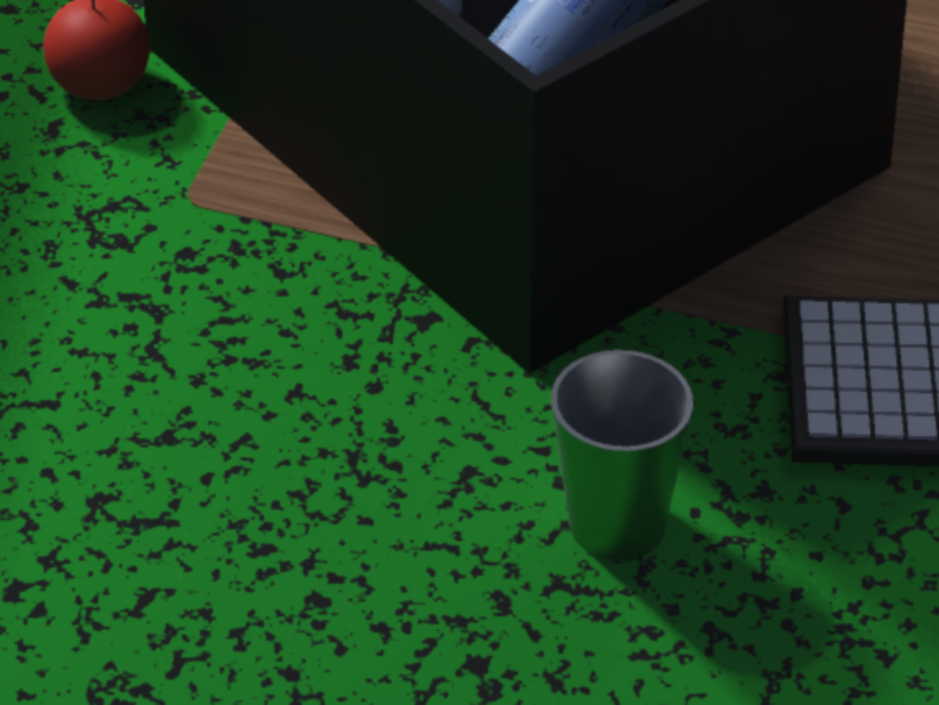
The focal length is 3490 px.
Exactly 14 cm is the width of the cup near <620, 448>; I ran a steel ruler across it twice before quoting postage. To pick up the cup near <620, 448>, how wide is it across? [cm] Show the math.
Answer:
True span ≈ 14.0 cm (given)
Answer: 14.0 cm
